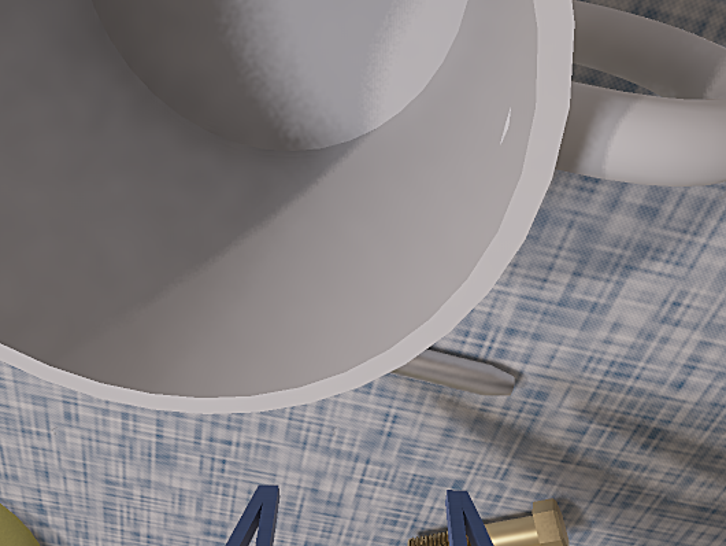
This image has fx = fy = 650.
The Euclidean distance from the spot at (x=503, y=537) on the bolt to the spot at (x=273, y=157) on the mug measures 15 cm.
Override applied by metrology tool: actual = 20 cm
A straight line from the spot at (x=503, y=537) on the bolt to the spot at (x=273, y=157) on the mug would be 20 cm long.
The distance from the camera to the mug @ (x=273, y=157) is 20 cm.
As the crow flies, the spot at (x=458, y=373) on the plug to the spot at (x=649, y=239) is 8 cm.
